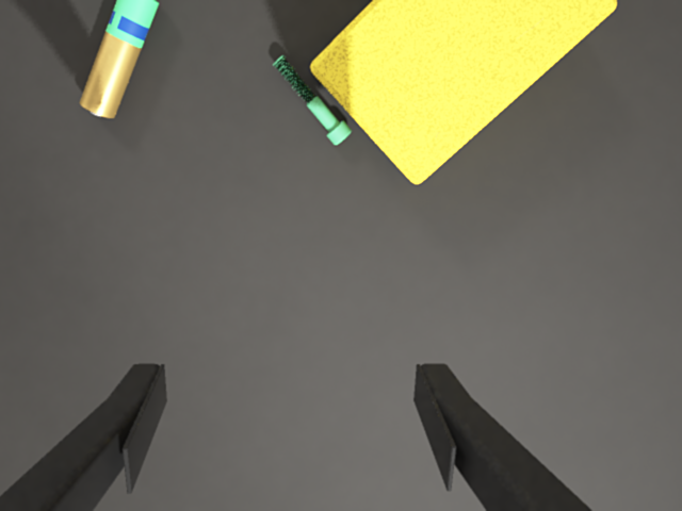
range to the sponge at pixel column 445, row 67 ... 20 centimeters
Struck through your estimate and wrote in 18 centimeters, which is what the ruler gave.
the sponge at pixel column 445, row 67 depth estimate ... 18 centimeters
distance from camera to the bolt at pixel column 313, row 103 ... 21 centimeters
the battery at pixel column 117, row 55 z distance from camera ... 19 centimeters
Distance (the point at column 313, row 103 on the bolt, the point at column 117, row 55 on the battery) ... 7 centimeters
